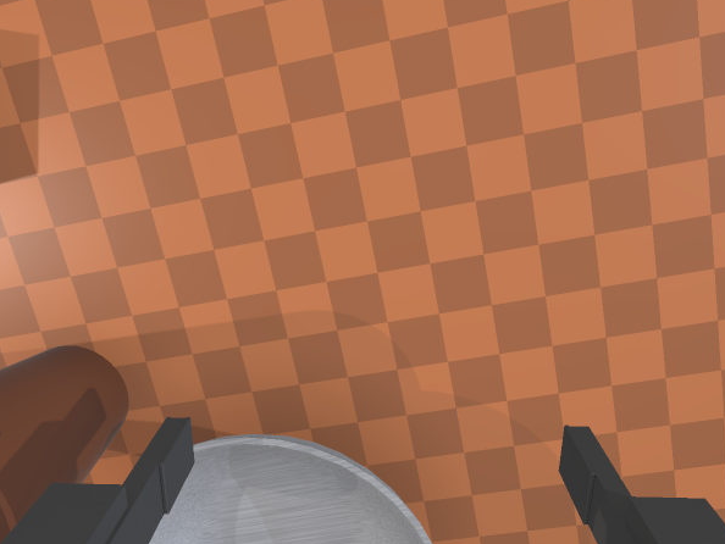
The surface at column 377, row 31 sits 235 millimetres from the camera.
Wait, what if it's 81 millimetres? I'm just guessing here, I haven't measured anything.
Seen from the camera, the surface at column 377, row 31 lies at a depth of 235 millimetres.
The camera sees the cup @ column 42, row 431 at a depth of 219 millimetres.
